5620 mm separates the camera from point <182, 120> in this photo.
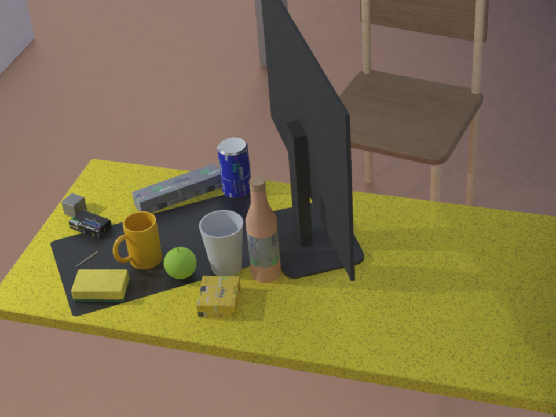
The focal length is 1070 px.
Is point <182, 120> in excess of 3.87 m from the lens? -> Yes
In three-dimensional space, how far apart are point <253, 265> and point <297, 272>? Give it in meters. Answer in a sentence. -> From point <253, 265> to point <297, 272> it is 0.12 m.
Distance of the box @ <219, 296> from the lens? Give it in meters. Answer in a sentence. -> The range from the camera to the box @ <219, 296> is 2.7 m.
